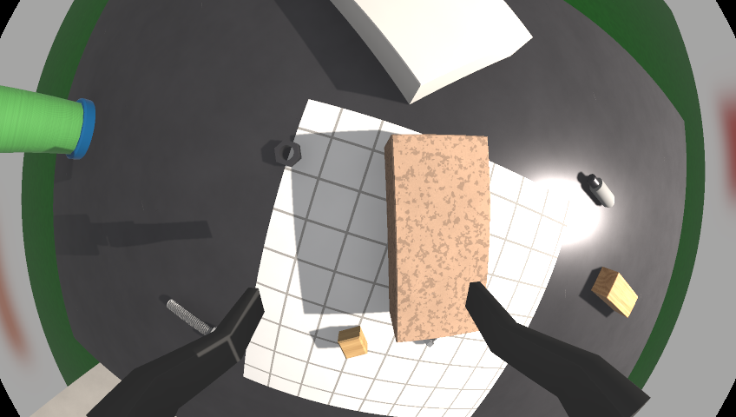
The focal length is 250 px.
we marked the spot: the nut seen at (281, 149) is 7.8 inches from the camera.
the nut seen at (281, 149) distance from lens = 7.8 inches
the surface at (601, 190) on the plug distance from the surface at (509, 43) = 7.5 inches
